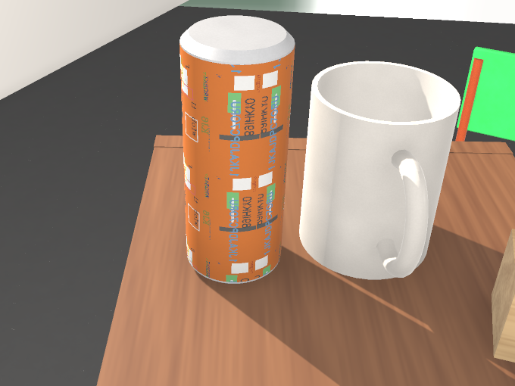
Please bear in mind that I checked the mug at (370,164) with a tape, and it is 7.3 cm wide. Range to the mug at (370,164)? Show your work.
Physical size ≈ 7.3 cm (from the question)
Opposite edges: (305, 156), (441, 183)
Size in pixels = √((441 − 305)² + (183 − 156)²) = 139 px
Focal length ≈ 630 px
Distance = focal length × physical size ÷ size in pixels = 630 × 7.3 ÷ 139 = 33.1 cm
